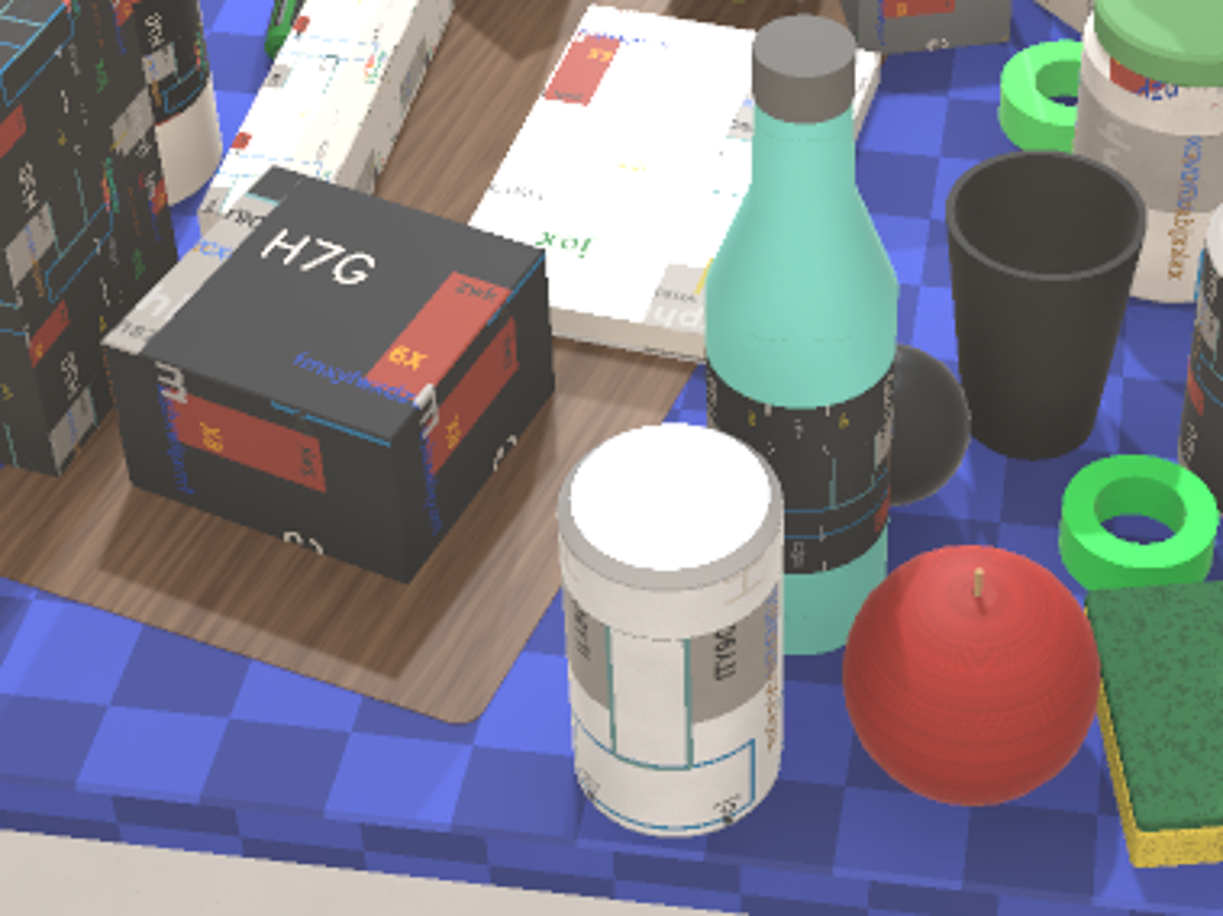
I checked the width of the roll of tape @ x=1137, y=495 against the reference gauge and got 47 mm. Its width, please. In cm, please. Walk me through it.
Physical span = 4.7 cm (your figure)
There's nothing to calculate: the width is 4.7 cm.
